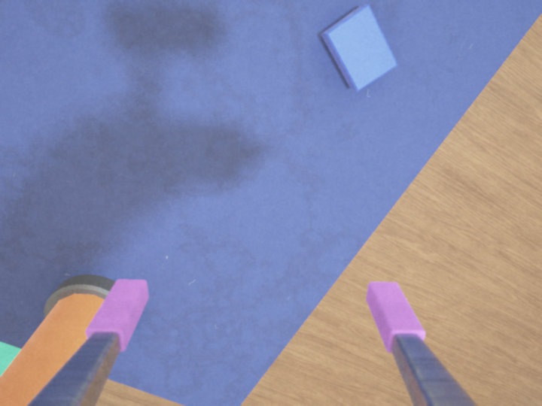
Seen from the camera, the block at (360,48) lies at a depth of 275 millimetres.
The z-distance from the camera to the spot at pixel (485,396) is 1360 millimetres.
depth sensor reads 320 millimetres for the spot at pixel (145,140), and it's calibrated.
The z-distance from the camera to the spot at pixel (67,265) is 368 millimetres.
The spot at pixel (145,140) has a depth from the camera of 320 millimetres.
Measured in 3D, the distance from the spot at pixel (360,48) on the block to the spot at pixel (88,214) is 281 millimetres.
